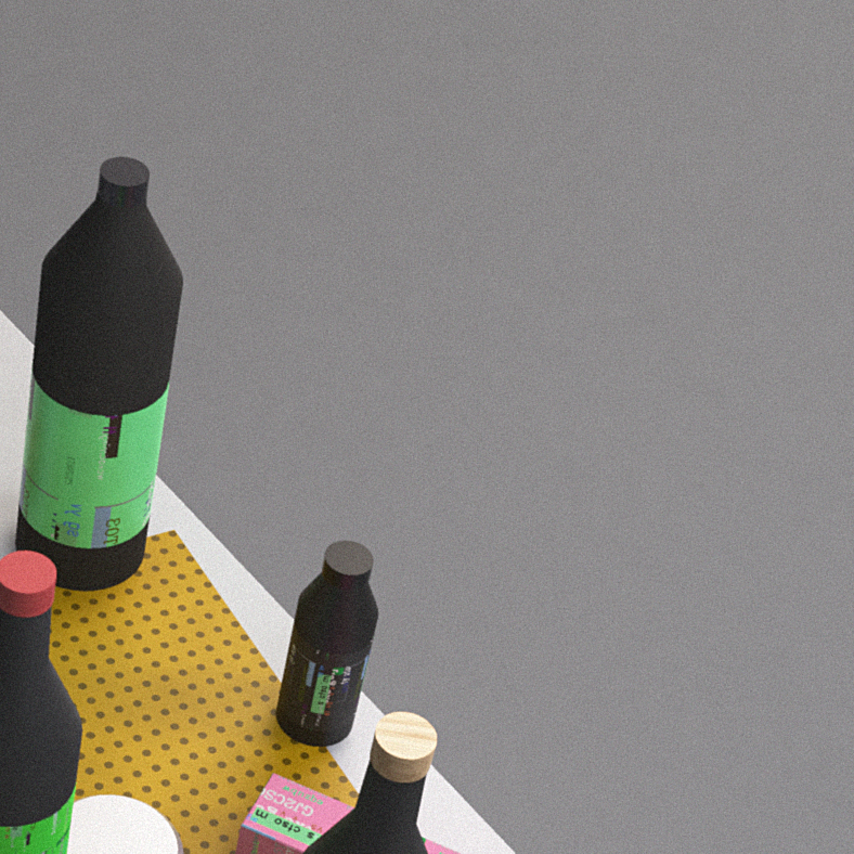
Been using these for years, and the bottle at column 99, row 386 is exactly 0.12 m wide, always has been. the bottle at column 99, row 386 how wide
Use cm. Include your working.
Real size = 12.0 cm (as stated)
Answer: 12.0 cm
